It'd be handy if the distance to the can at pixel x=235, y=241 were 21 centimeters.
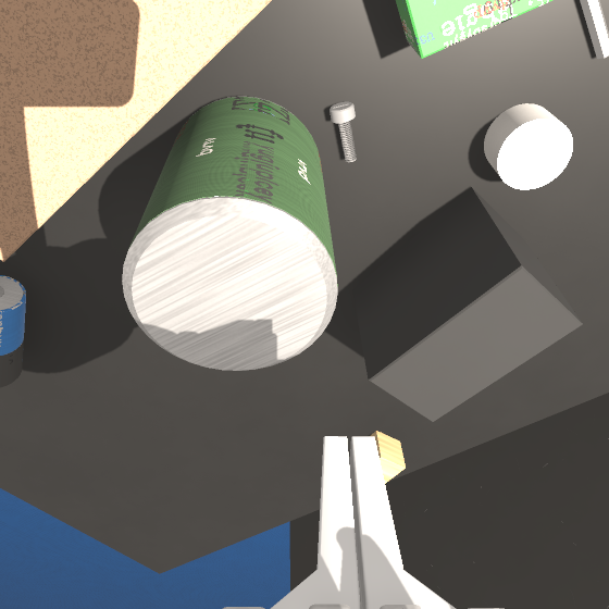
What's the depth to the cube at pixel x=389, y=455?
38.8 centimeters
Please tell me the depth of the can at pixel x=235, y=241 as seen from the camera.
16.8 centimeters
